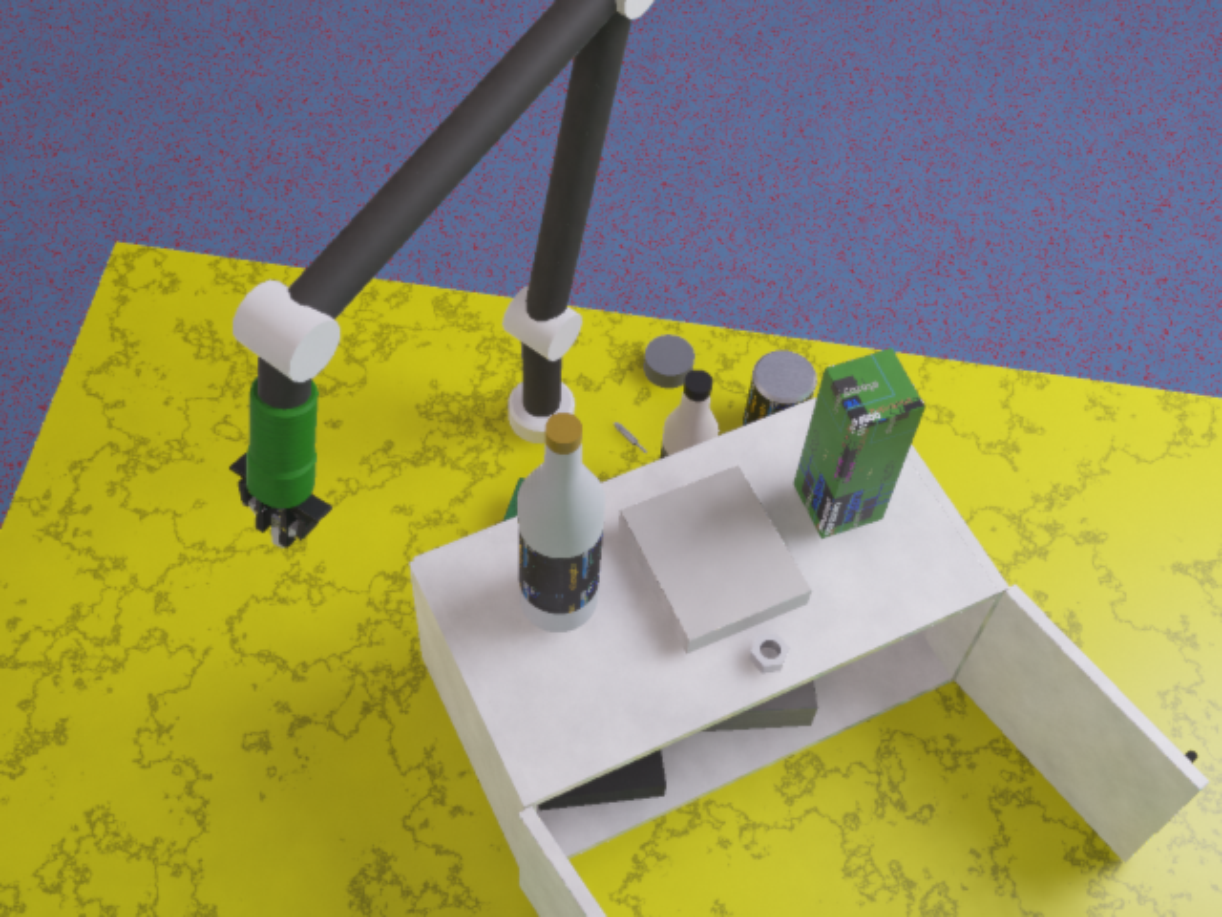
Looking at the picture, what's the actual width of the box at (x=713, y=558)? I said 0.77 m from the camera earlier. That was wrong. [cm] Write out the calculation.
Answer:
Depth ~ 152.1 cm
Endpoints: (654, 588), (772, 526)
Span in pixels = sqrt((772 - 654)**2 + (588 - 526)**2) = 133 px
Focal length ~ 1580 px
Real span = depth * span in pixels / focal length = 152.1 * 133 / 1580 = 12.8 cm
